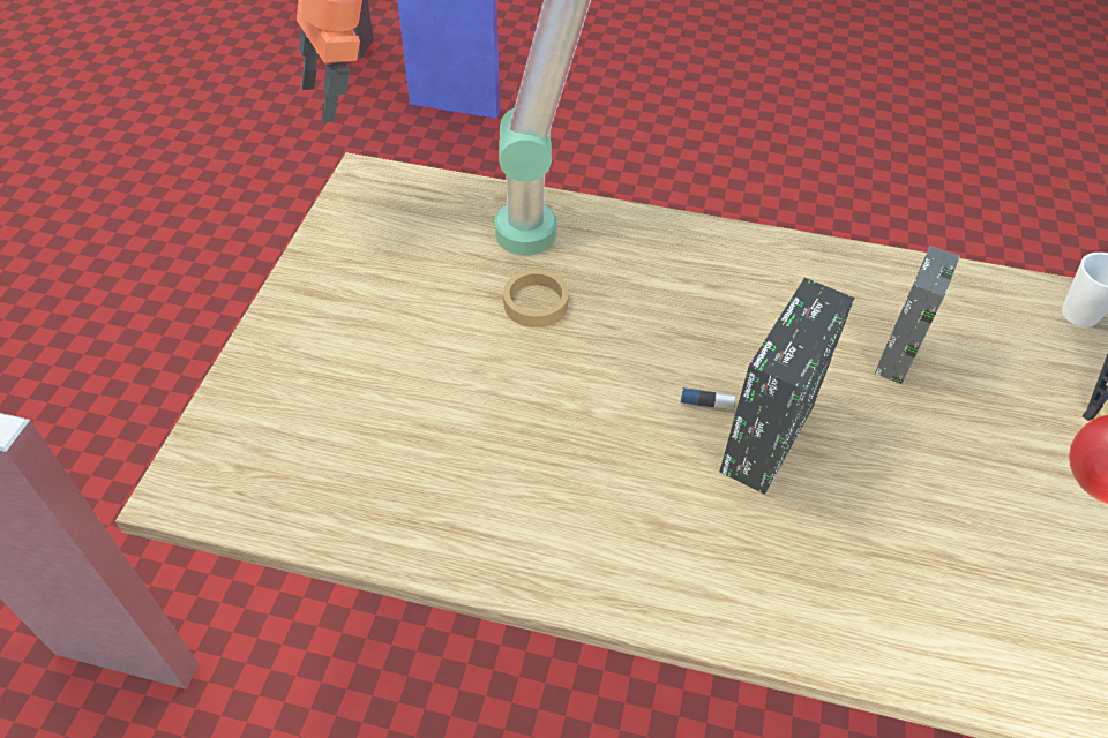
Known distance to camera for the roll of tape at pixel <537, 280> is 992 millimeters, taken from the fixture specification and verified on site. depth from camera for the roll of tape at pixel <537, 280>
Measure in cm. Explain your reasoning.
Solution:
Depth ≈ 99.2 cm, as given
No estimate is needed, so the answer is 99.2 cm.
